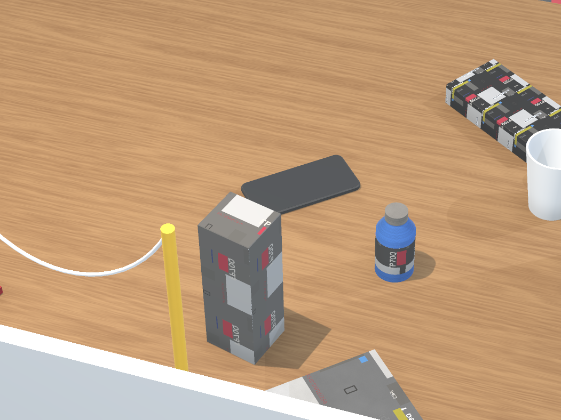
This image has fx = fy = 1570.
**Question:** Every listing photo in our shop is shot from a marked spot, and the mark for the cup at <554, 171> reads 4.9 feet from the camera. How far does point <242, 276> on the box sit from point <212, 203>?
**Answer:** 0.8 feet

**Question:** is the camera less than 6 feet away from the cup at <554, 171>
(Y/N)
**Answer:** Y

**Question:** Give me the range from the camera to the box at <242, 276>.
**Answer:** 4.4 feet

